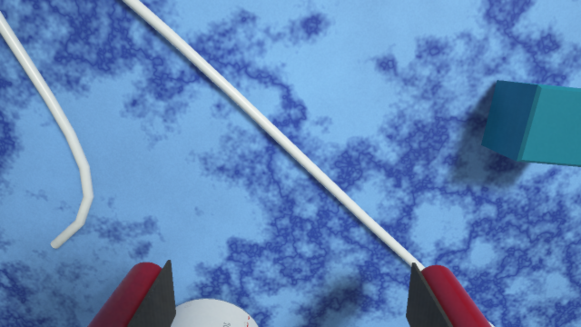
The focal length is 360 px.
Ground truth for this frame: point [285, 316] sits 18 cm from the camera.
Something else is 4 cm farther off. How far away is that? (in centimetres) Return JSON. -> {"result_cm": 22}
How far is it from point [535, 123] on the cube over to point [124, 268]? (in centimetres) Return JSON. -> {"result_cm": 18}
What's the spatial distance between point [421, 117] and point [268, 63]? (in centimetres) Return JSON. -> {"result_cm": 6.7}
